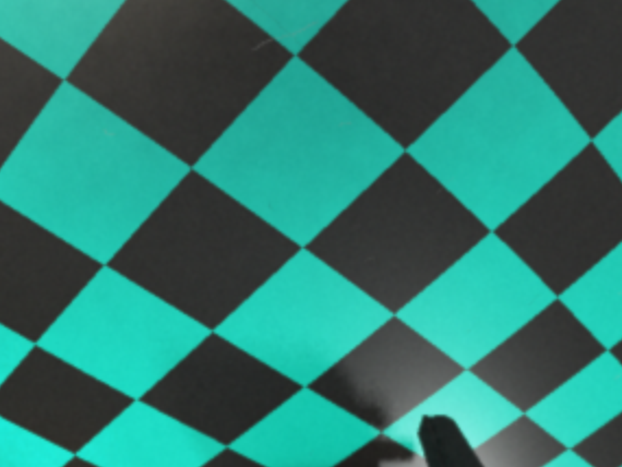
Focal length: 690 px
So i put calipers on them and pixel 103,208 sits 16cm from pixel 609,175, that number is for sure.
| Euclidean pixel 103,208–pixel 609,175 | 16cm |
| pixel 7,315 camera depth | 21.2cm |
